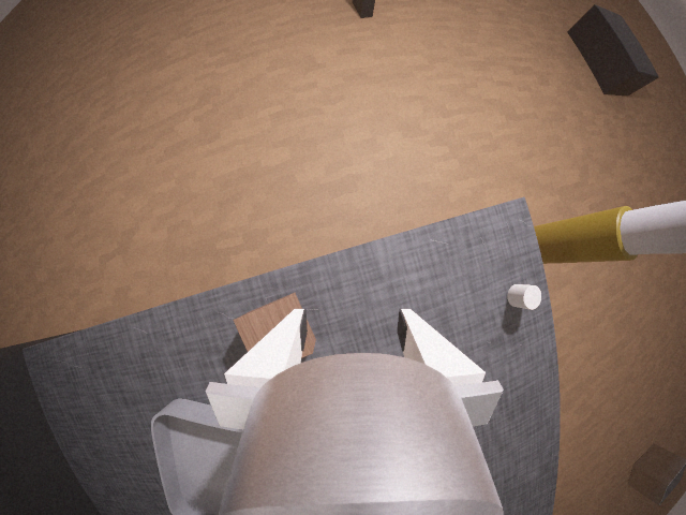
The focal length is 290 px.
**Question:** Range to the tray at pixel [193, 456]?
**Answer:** ~29.7 cm

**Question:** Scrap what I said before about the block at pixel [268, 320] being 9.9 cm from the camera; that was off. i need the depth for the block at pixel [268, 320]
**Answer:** ~25.6 cm

